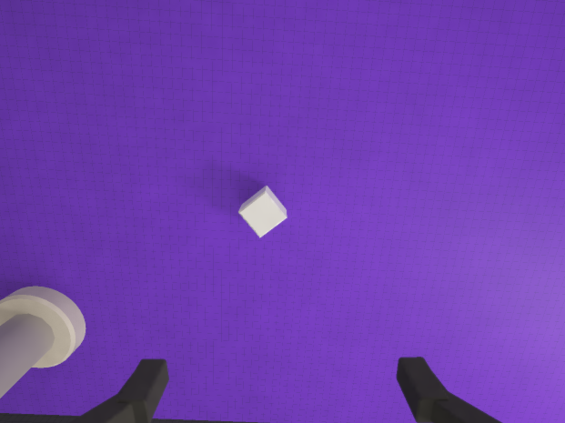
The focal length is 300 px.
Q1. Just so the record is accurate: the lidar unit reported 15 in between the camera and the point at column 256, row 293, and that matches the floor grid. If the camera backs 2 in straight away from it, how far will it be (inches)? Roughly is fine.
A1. 17 in

